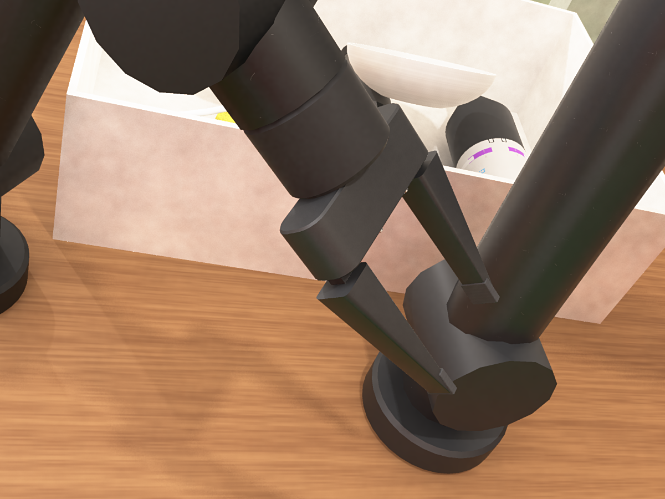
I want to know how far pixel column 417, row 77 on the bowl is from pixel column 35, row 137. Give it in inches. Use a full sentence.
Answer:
A straight line from pixel column 417, row 77 on the bowl to pixel column 35, row 137 would be 15.5in long.
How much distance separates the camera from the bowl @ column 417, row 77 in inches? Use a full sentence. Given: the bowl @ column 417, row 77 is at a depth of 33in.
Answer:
In camera coordinates, the bowl @ column 417, row 77 has a depth of 33in.
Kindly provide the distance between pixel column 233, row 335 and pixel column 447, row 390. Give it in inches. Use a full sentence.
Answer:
The segment joining pixel column 233, row 335 and pixel column 447, row 390 has a length of 12.7in.
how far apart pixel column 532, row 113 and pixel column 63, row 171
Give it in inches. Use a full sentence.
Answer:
In the real scene, pixel column 532, row 113 and pixel column 63, row 171 are separated by 27.2in, point to point.
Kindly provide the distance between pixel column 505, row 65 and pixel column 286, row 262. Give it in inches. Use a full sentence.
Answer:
In the real scene, pixel column 505, row 65 and pixel column 286, row 262 are separated by 20in, point to point.
